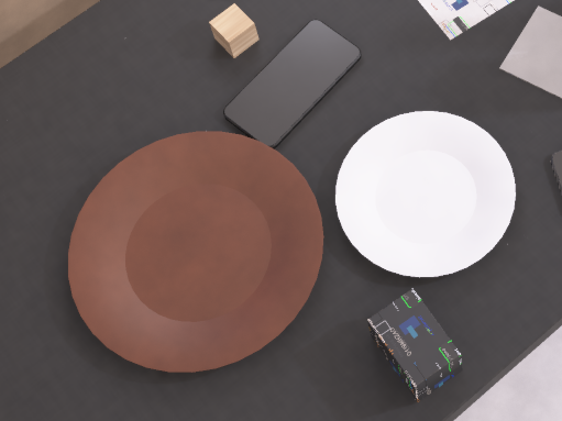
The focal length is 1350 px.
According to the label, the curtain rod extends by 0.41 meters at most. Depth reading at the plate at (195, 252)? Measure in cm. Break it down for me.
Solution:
Actual size ≈ 26.1 cm
Opposite edges: (78, 310), (313, 193)
Size in the image = √((313 - 78)² + (310 - 193)²) = 263 px
Depth = focal length · actual size / size in the image = 1350 · 26.1 / 263 = 134.0 cm
